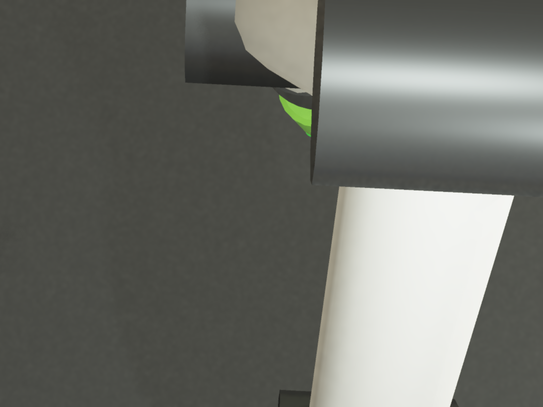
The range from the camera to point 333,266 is 78.3 centimeters.
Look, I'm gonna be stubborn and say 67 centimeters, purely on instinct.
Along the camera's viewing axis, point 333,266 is 78.3 centimeters out.
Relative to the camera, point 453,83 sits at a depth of 61.4 centimeters.
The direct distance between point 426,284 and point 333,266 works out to 6.2 centimeters.
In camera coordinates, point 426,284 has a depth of 73.3 centimeters.
